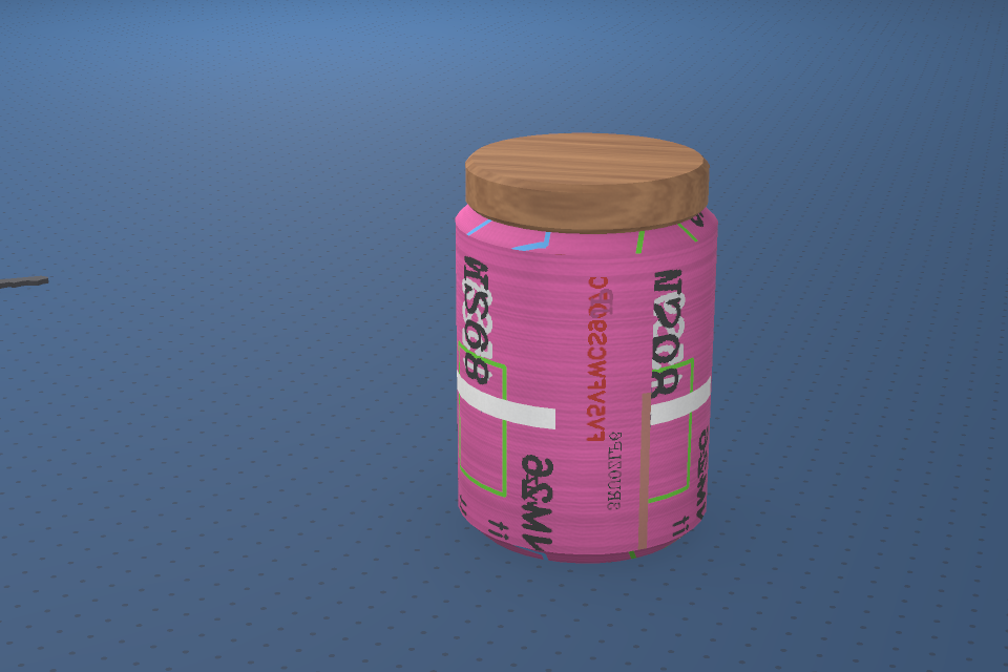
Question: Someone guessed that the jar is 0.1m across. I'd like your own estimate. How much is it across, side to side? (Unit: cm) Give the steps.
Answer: Depth ≈ 53.6 cm
Endpoints: (457, 348), (712, 348)
Size in the image = 712 − 457 = 255 px
Focal length ≈ 1710 px
Physical size = depth × size in the image ÷ focal length = 53.6 × 255 ÷ 1710 = 8.0 cm
